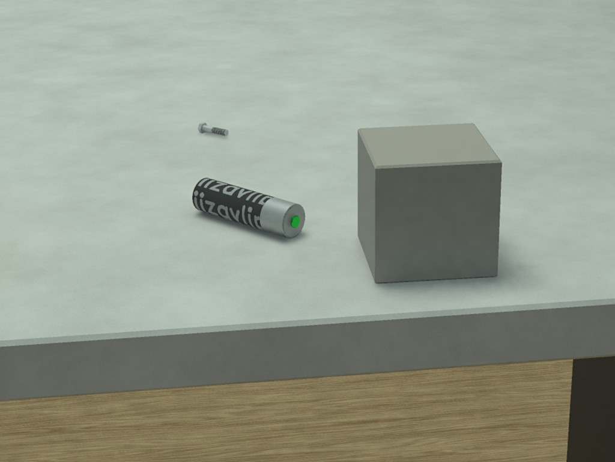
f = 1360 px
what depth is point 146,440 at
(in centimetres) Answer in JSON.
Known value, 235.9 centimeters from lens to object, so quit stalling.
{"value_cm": 235.9}

